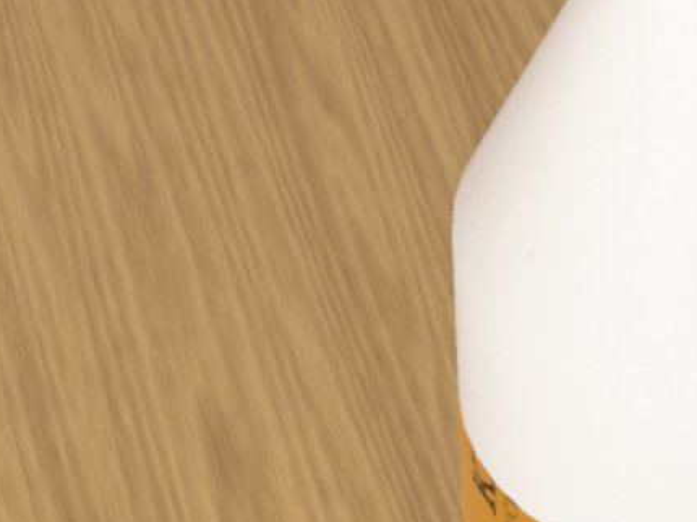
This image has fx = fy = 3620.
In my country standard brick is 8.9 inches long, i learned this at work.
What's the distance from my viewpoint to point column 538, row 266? It's about 20.3 inches away.
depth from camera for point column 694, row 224 About 19.7 inches.
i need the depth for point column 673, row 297 19.9 inches from the camera.
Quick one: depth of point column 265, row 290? About 31.1 inches.
